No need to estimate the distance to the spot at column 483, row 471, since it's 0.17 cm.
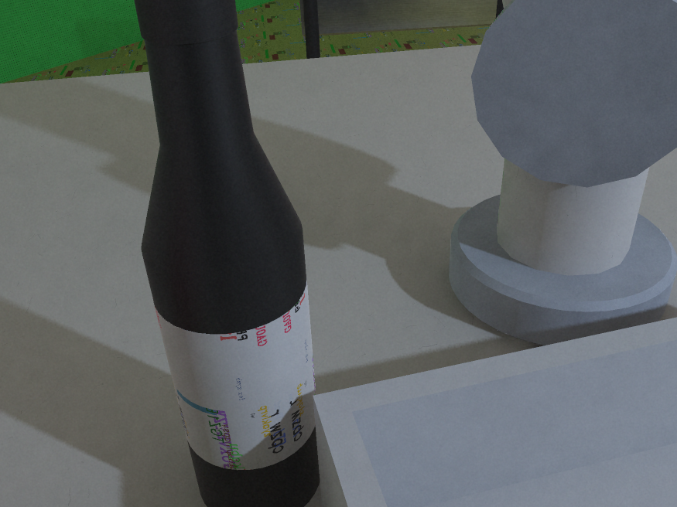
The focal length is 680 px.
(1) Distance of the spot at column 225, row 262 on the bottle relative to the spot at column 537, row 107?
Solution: 18.6 cm or so.
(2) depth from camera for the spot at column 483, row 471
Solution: It looks closer to 30.5 cm, so I'd double-check that 0.17 cm.
